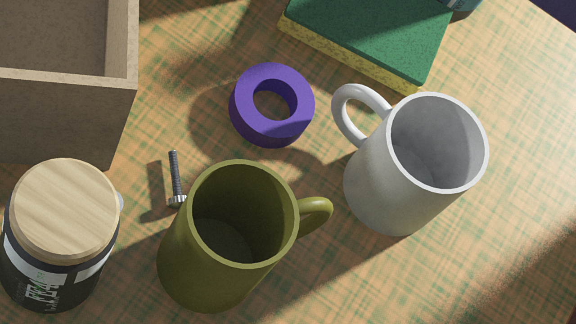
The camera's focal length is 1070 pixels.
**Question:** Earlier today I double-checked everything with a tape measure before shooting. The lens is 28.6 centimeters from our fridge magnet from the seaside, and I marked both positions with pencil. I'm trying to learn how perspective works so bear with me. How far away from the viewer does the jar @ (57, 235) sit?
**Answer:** 55.7 centimeters.

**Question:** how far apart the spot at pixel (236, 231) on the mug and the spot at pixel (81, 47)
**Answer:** 16.3 centimeters.

